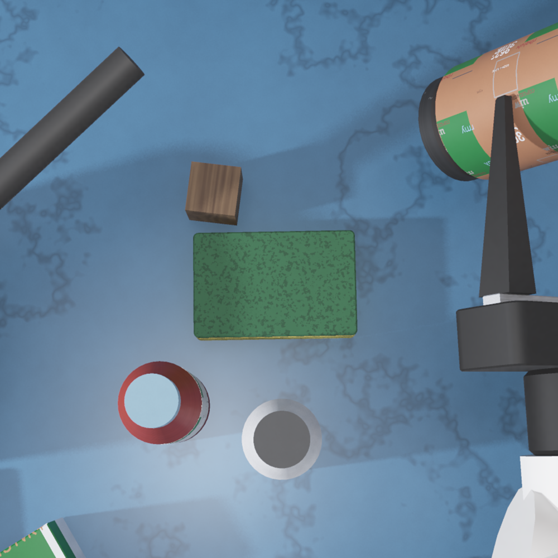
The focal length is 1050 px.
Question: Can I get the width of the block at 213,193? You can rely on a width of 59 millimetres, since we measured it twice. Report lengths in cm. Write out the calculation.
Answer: Physical size = 5.9 cm (your figure)
Answer: 5.9 cm
